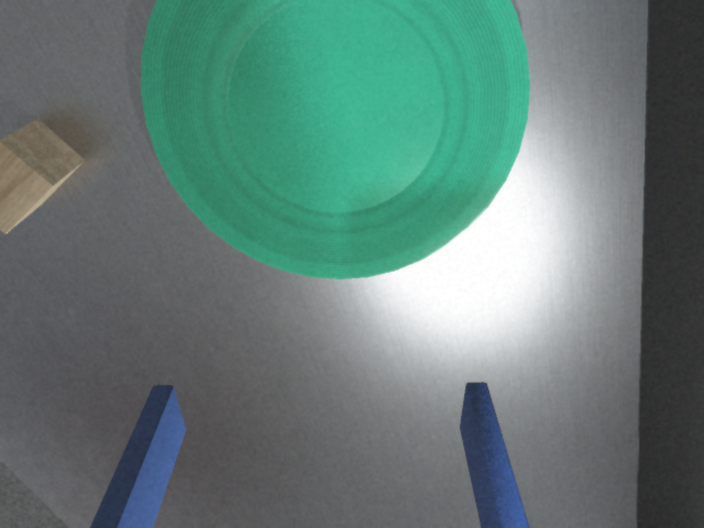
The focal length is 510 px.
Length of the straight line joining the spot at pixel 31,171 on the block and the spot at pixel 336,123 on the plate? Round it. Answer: 21 cm
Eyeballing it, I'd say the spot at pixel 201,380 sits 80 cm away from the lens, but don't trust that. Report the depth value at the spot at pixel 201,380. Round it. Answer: 52 cm
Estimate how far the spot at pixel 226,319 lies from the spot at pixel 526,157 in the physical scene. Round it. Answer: 30 cm
